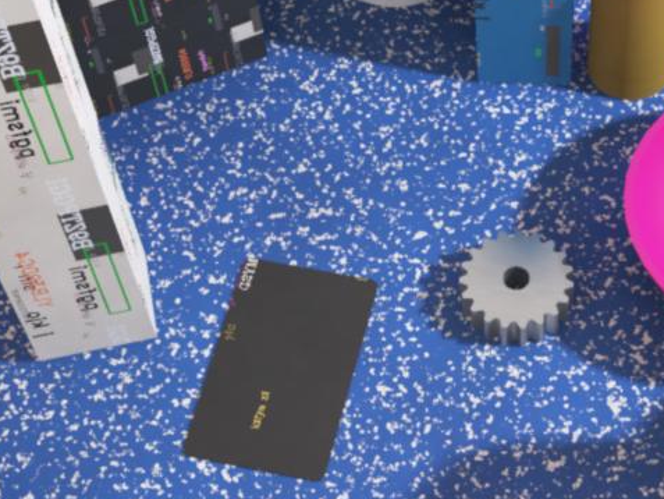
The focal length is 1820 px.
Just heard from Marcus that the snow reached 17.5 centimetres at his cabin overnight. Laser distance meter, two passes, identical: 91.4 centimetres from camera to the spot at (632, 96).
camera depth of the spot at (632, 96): 91.4 centimetres.
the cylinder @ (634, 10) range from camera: 85.6 centimetres.
